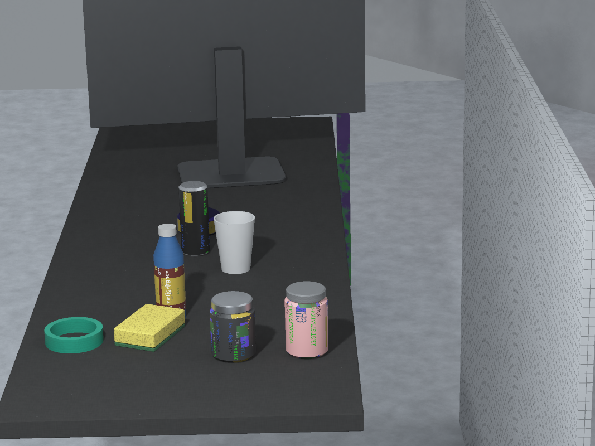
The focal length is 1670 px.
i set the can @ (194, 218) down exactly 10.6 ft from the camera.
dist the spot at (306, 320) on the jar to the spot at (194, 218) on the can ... 1.8 ft.
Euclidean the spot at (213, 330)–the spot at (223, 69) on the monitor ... 3.3 ft.
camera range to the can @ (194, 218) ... 10.6 ft.
